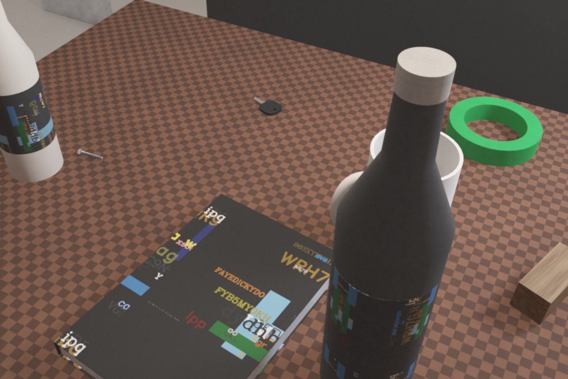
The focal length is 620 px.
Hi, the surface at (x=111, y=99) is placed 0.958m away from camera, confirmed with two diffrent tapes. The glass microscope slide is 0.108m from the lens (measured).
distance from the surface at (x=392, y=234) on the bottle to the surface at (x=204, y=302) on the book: 0.283m
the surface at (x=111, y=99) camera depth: 0.958m
